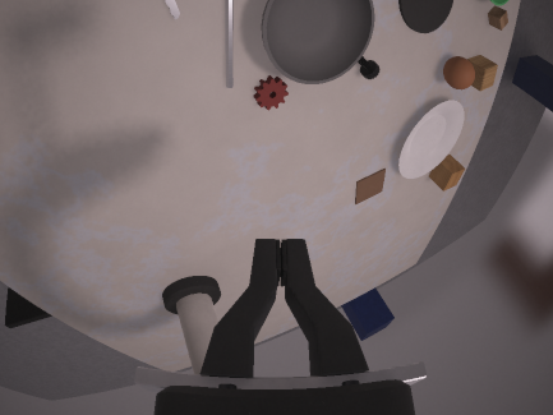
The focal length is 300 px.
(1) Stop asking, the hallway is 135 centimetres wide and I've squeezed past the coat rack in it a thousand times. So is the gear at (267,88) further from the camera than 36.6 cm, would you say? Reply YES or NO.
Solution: NO
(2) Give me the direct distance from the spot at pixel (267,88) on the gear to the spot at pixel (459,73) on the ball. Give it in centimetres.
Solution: 23.7 cm
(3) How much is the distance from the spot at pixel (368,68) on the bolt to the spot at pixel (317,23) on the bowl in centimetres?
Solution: 7.2 cm
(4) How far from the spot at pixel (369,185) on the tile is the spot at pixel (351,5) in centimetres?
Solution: 26.8 cm
